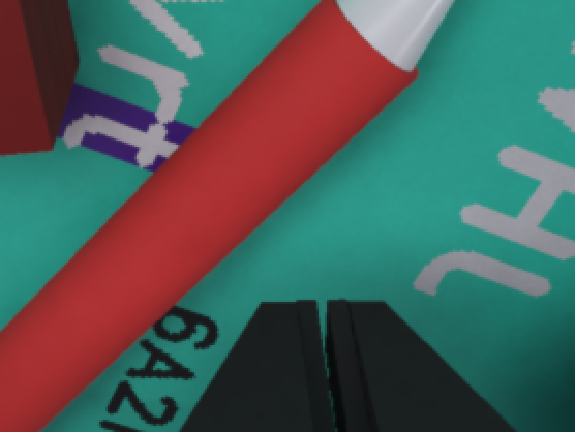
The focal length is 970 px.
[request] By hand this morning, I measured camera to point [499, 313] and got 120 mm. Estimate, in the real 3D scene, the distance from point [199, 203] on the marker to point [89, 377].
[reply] approximately 27 mm
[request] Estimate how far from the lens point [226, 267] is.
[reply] approximately 114 mm
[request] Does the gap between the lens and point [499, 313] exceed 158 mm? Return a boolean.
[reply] false
